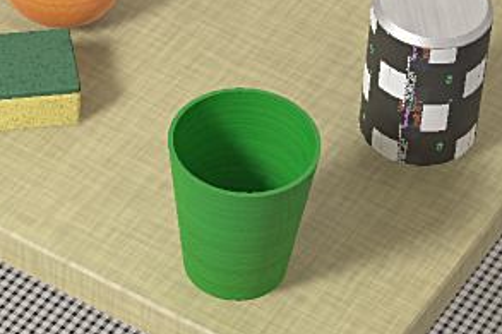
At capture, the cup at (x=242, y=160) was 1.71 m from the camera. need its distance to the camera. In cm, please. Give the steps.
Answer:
Distance = 171.0 cm (from the question)
There's nothing to calculate: the depth is 171.0 cm.
